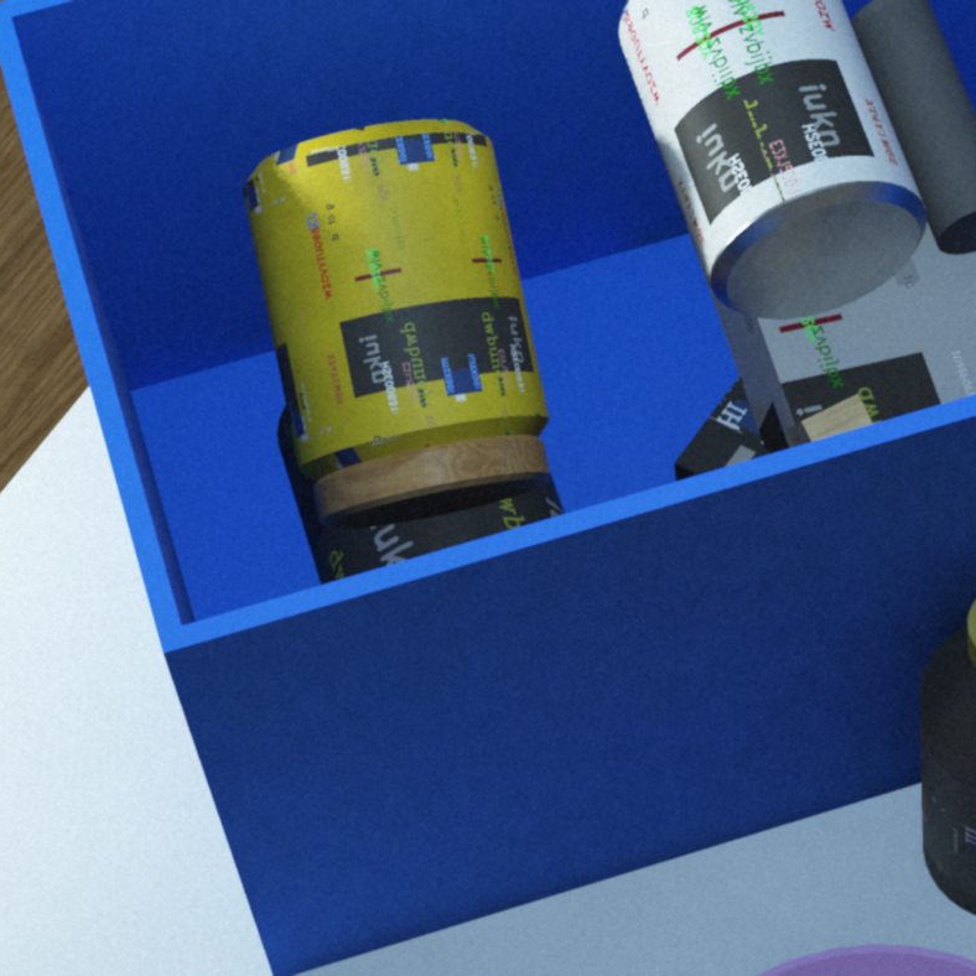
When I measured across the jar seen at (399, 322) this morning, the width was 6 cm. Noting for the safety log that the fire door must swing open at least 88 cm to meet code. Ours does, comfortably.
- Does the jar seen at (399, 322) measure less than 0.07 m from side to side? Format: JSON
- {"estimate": true}
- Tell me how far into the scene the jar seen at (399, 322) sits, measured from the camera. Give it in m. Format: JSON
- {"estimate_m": 0.91}
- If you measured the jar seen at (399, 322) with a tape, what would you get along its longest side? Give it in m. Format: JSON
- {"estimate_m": 0.1}
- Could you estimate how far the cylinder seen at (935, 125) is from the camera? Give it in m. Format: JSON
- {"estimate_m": 0.96}
